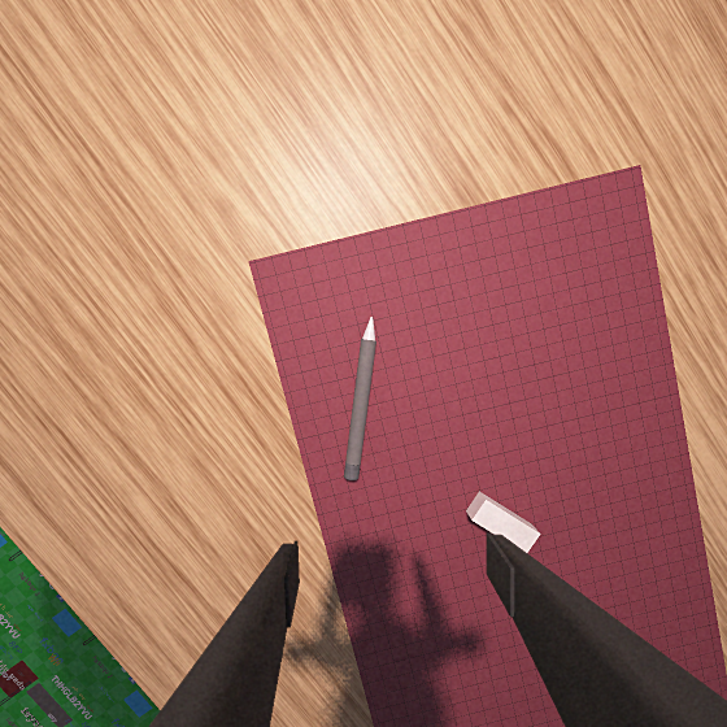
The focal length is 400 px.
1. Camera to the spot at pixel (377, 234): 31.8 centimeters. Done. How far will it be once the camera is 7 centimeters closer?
24.8 centimeters
